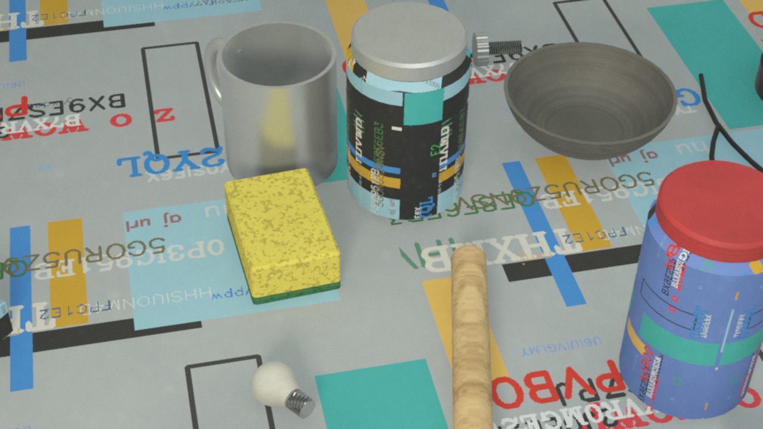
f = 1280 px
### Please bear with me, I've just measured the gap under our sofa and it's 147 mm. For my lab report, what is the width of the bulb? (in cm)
2.4

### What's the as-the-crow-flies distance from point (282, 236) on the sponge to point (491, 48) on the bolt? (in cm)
30.6

